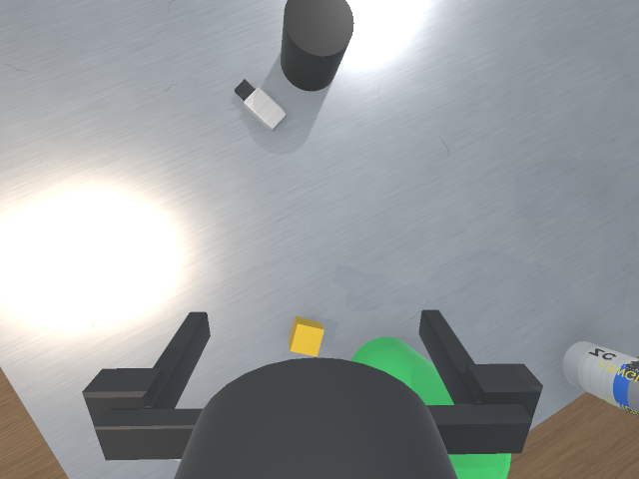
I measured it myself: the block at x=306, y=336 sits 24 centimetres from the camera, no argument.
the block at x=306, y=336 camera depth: 24 centimetres
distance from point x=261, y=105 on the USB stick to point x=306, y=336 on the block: 19 centimetres
